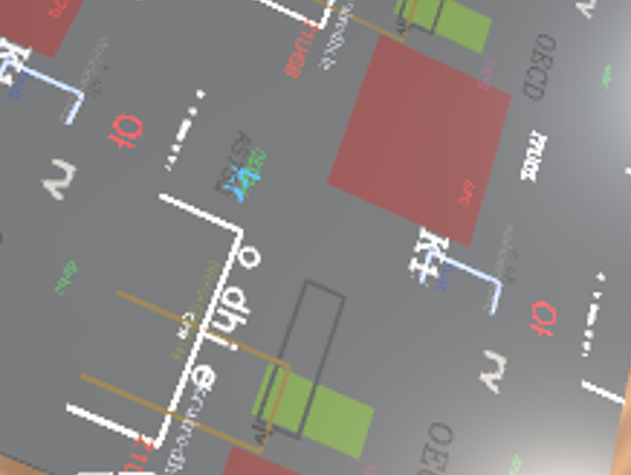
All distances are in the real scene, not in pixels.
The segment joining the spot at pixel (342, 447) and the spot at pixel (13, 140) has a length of 62 mm.
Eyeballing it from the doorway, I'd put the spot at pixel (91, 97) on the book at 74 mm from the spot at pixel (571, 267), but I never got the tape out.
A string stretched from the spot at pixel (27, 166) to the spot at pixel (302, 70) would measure 45 mm.
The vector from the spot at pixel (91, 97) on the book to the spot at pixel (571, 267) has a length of 78 mm.
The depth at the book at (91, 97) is 131 mm.
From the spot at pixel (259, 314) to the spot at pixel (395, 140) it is 36 mm.
